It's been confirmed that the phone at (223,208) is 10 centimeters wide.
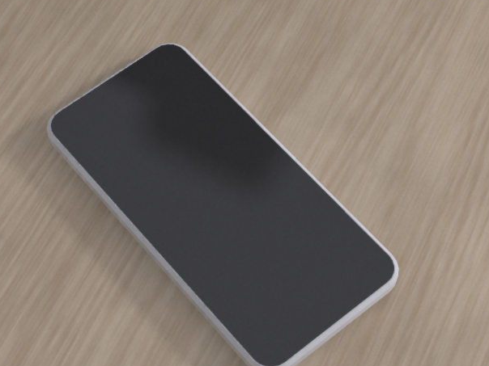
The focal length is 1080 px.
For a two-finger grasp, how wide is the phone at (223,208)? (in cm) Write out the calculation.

Physical span = 10.0 cm, as given
No estimate is needed, so the answer is 10.0 cm.
